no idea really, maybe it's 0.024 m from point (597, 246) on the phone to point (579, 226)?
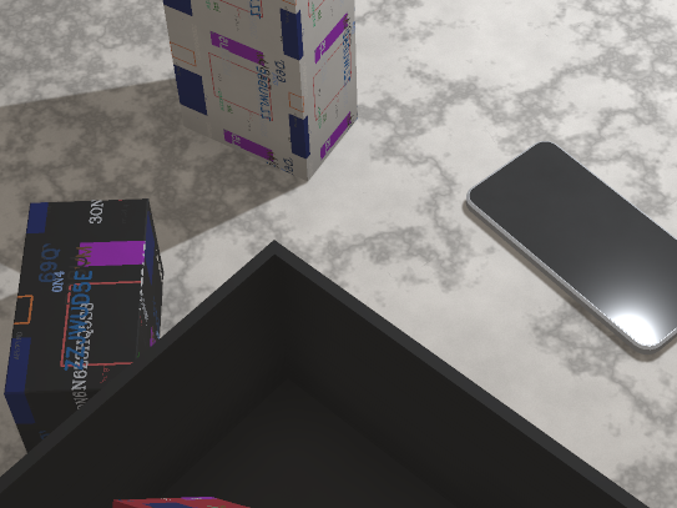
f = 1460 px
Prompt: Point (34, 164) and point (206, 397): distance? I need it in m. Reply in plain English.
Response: Straight-line distance, point (34, 164) to point (206, 397): 0.253 m.

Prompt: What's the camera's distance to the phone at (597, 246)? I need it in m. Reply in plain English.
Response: In camera coordinates, the phone at (597, 246) has a depth of 0.881 m.

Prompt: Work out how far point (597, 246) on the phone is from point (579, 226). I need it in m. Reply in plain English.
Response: The straight-line distance between point (597, 246) on the phone and point (579, 226) is 0.018 m.

